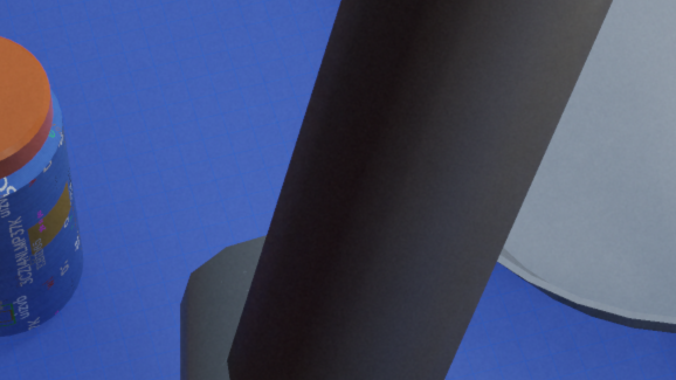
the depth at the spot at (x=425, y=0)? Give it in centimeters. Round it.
It's 67 cm away.
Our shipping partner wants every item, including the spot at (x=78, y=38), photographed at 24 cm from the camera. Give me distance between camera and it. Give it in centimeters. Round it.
It's about 116 cm away.
